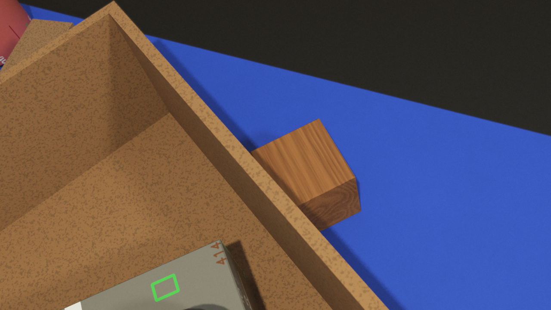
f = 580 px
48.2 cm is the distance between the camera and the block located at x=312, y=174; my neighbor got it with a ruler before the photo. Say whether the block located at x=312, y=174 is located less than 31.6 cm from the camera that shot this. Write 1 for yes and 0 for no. 0
